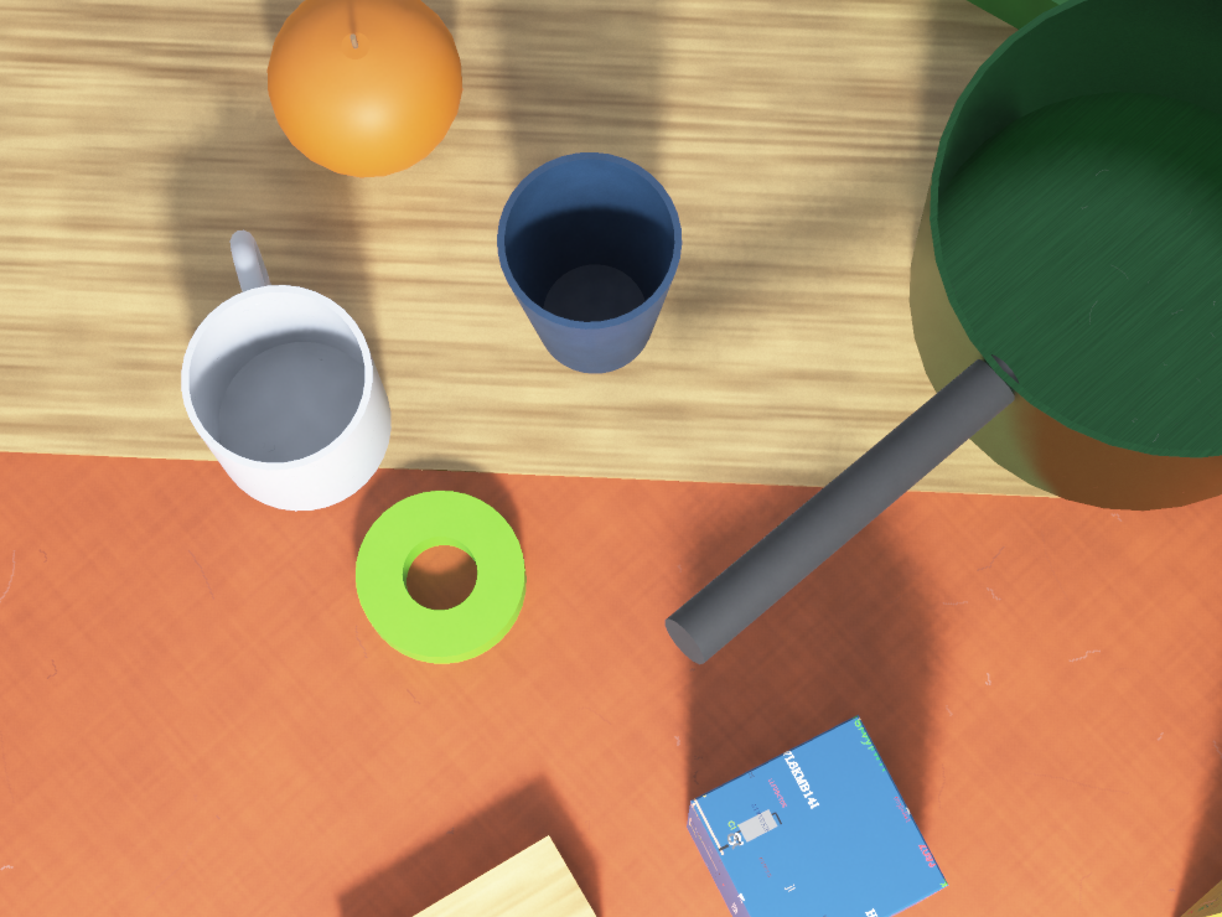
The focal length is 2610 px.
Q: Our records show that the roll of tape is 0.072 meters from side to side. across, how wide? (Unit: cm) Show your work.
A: True size ≈ 7.2 cm (as stated)
No estimate is needed, so the answer is 7.2 cm.
